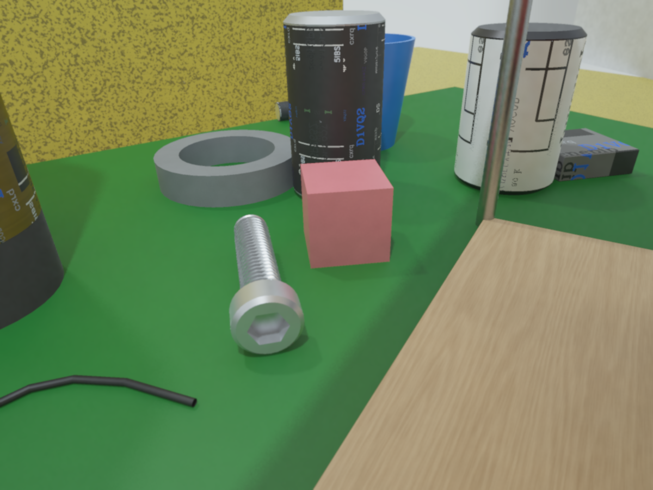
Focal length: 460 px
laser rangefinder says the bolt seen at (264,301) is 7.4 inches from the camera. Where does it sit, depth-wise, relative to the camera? 7.4 inches
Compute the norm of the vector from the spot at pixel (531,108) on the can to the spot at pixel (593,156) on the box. 3.5 inches
